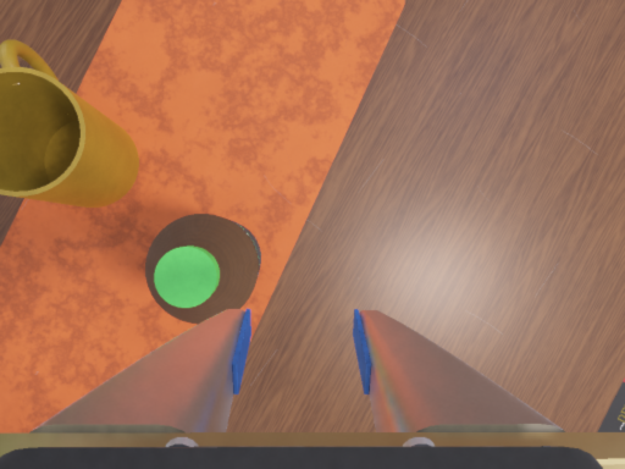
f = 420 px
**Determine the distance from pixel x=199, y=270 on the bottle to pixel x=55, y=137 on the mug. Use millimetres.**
244 mm.

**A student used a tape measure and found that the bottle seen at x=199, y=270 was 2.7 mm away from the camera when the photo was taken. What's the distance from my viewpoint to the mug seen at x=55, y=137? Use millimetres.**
357 mm.

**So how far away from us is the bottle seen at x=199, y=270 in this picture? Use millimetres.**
2.7 mm can't be right. It looks like about 207 mm.

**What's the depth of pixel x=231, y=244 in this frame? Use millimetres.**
244 mm.

